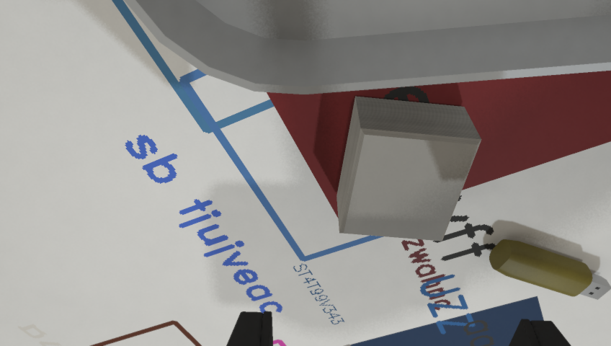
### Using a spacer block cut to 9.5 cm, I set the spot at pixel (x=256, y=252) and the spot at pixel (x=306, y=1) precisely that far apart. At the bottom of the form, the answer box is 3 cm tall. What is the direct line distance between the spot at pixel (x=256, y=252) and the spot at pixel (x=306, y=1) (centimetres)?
9.5 cm

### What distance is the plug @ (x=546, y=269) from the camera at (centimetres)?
about 16.9 cm

